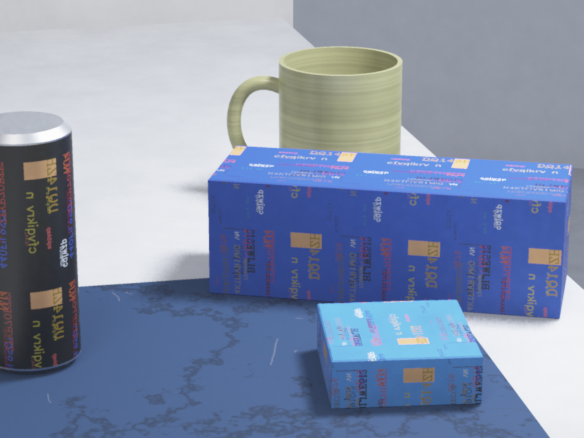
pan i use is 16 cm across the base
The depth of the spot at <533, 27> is 372.9 cm.
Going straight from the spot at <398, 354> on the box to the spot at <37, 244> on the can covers 19.6 cm.
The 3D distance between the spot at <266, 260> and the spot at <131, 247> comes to 12.8 cm.
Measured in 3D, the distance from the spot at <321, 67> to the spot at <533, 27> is 255.1 cm.
